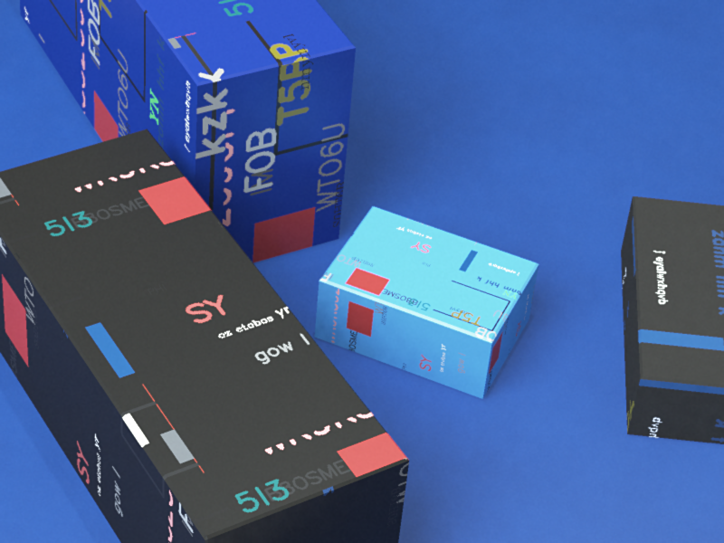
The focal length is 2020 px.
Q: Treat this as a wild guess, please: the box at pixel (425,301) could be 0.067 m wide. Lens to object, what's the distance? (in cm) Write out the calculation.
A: True span ≈ 7.1 cm
Endpoints: (331, 265), (518, 334)
Span in pixels = √((518 - 331)² + (334 - 265)²) = 199 px
Depth = focal length · true span / span in pixels = 2020 · 7.1 / 199 = 72.1 cm
